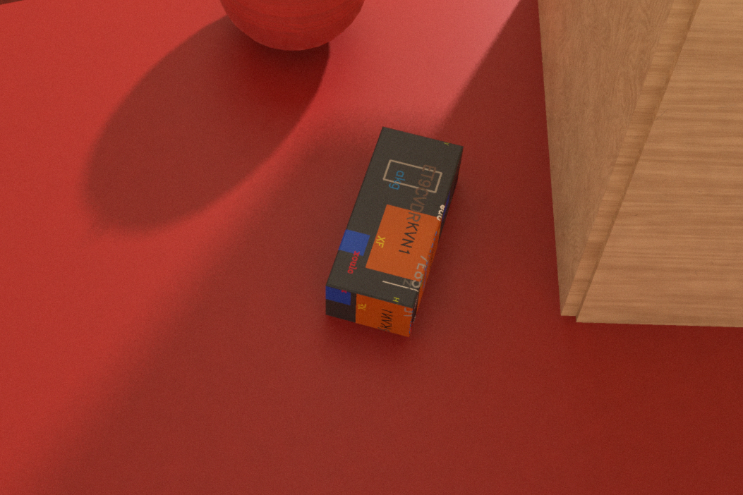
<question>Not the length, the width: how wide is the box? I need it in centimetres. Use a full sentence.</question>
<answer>Edge to edge, the box spans 4.4 cm.</answer>
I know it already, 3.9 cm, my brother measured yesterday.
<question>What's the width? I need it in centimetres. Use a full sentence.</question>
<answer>Measured across, the box comes to 3.9 cm.</answer>
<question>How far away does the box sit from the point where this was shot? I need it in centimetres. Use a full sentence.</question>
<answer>Relative to the camera, the box sits at a depth of 49.3 cm.</answer>
